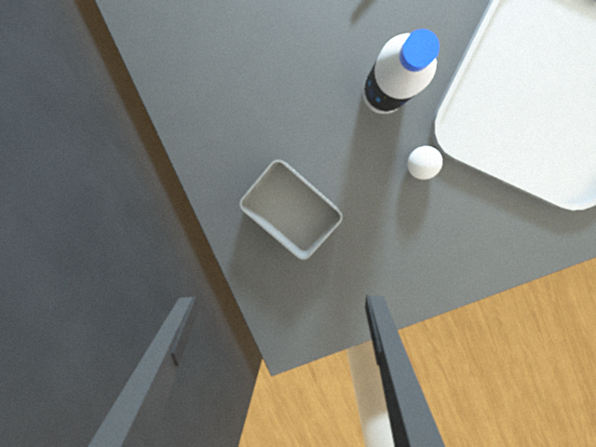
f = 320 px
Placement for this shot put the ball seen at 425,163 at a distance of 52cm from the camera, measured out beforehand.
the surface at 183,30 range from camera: 55.7cm
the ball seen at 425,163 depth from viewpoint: 52cm
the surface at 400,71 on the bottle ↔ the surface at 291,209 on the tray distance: 28.9cm
